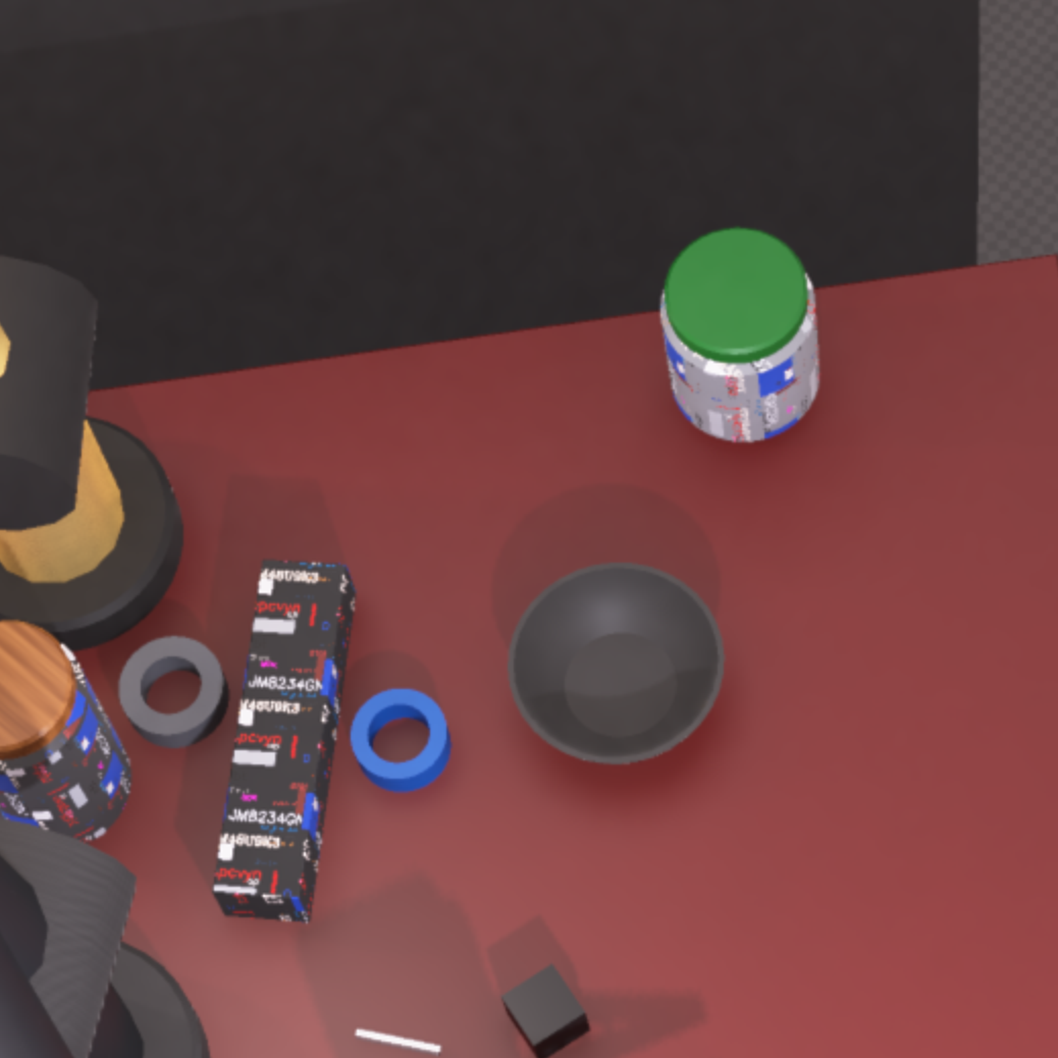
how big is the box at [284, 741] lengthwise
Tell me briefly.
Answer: The overall length of the box at [284, 741] works out to 19 cm.
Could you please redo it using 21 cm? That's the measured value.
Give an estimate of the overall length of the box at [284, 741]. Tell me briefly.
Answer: The span of the box at [284, 741] along its longest direction is 21 cm.
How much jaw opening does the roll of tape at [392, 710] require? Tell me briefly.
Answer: The span of the roll of tape at [392, 710] from edge to edge is 5 cm.
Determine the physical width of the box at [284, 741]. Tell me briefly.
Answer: For the box at [284, 741], the width is 6 cm.
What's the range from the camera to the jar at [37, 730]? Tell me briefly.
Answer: The jar at [37, 730] is at a depth of 208 cm.
